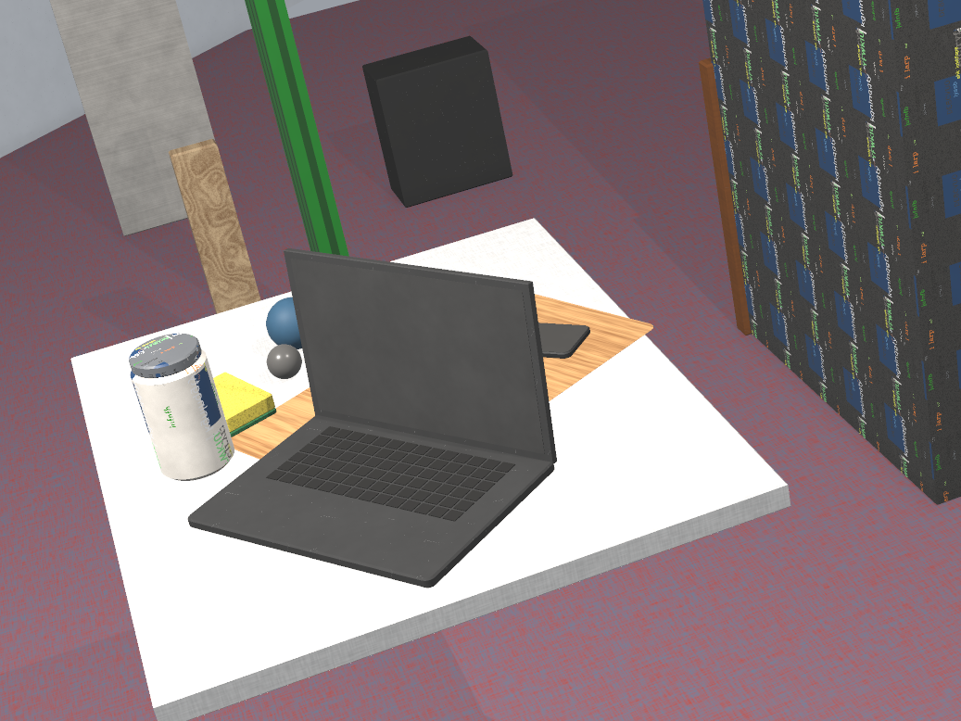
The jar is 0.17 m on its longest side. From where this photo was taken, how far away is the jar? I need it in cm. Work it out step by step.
Actual size = 17.0 cm, as given
Endpoints: (159, 336), (203, 477)
Size in the image = sqrt((203 - 159)^2 + (477 - 336)^2) = 148 px
Focal length ≈ 1800 px
Depth = focal length * actual size / size in the image = 1800 * 17.0 / 148 = 206.8 cm
